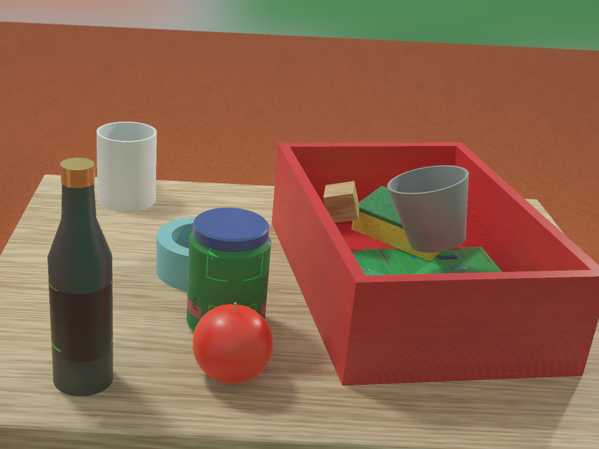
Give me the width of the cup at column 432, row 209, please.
roughly 3 in
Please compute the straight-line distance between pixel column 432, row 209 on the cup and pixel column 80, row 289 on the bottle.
roughly 15.5 in
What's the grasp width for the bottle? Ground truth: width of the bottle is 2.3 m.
2.3 m can't be right. It looks like about 2.3 in.
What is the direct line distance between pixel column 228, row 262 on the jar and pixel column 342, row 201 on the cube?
roughly 8.2 in
